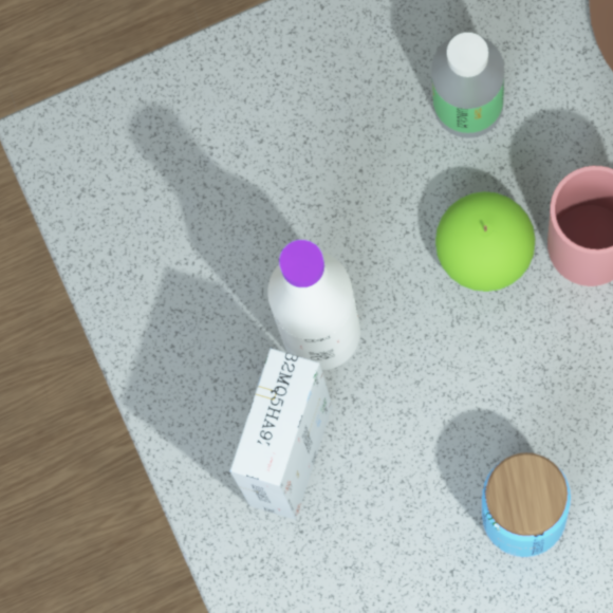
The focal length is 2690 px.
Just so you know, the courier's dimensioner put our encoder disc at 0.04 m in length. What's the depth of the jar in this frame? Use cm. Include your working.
Physical span ≈ 6.1 cm
Endpoints: (482, 504), (569, 504)
Apparent span = 569 - 482 = 87 px
Depth = focal length × physical span / apparent span = 2690 × 6.1 / 87 = 188.6 cm
